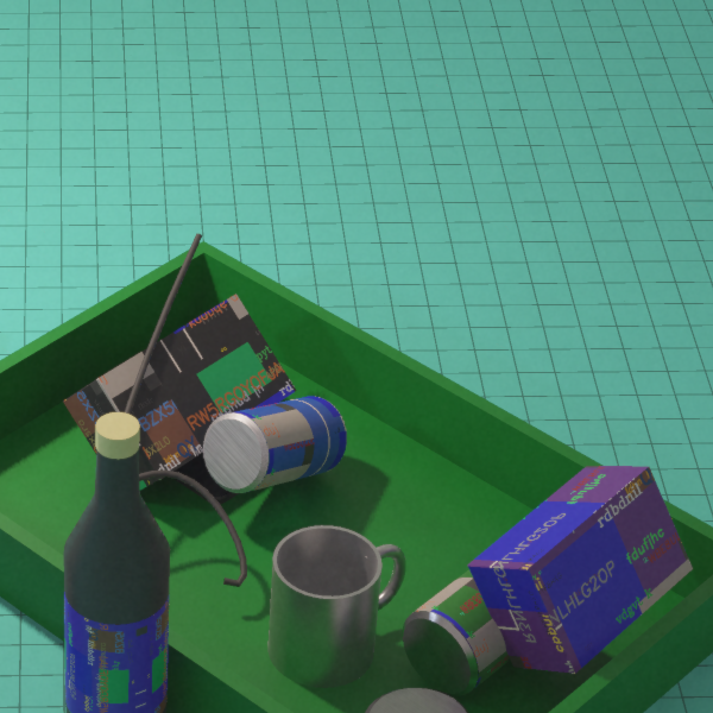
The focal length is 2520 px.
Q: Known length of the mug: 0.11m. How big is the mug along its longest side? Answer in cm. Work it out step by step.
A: Actual size = 11.0 cm (from the question)
There's nothing to calculate: the length is 11.0 cm.
